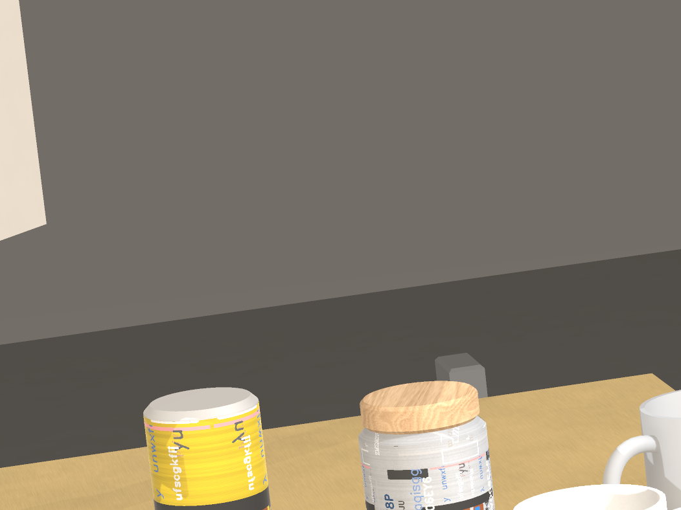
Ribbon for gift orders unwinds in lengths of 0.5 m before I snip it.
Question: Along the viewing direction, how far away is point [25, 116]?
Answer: Approx. 7.73 m.

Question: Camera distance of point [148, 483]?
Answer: Approx. 2.66 m.

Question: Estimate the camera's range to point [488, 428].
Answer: Approx. 2.71 m.

